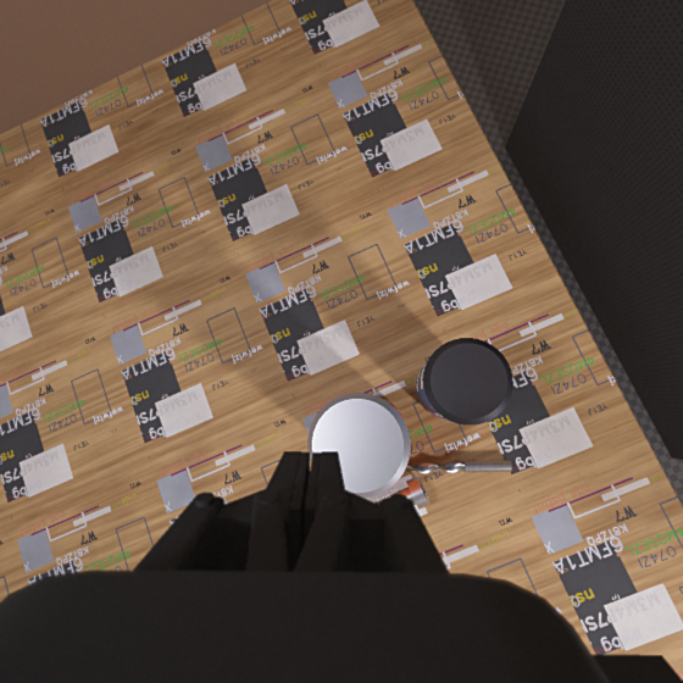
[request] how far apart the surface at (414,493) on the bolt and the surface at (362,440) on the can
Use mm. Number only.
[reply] 115
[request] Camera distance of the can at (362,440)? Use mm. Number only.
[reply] 280
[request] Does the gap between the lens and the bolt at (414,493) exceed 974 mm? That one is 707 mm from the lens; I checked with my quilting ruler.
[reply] No
